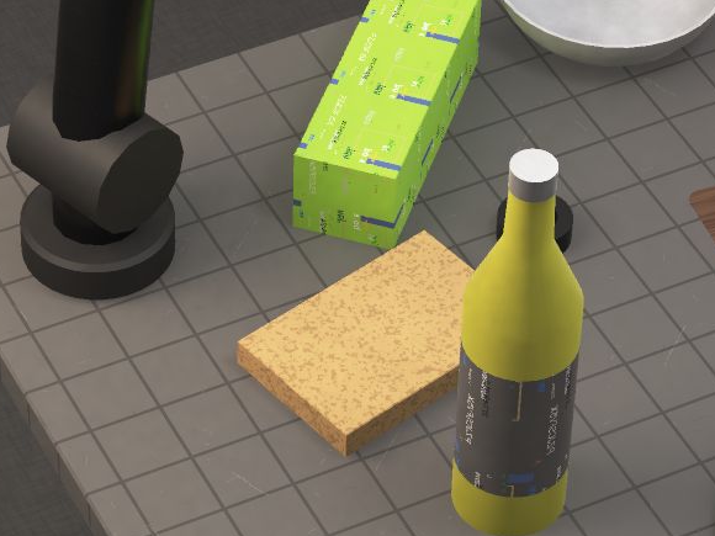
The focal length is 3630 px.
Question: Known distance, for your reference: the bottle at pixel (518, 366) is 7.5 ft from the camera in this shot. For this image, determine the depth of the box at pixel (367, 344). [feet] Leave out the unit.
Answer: 8.2

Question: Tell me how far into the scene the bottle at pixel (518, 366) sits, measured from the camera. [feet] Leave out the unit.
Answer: 7.5

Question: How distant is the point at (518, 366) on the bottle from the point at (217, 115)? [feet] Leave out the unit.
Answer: 1.6

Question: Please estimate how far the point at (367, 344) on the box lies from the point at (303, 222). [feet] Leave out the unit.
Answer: 0.5

